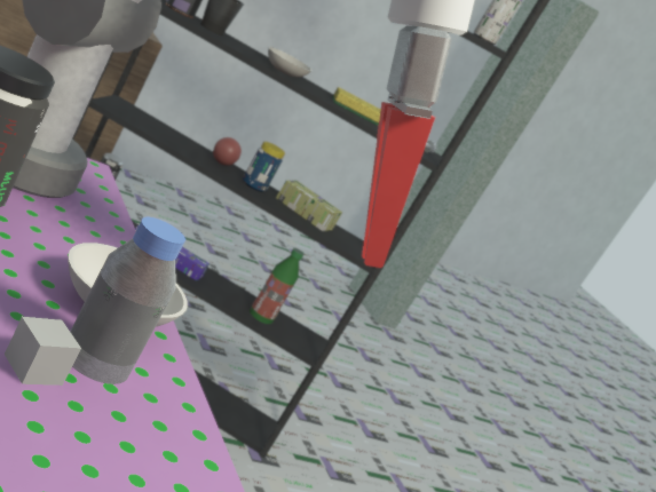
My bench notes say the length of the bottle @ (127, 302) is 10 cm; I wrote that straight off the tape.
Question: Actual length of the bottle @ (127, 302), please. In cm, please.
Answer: 10

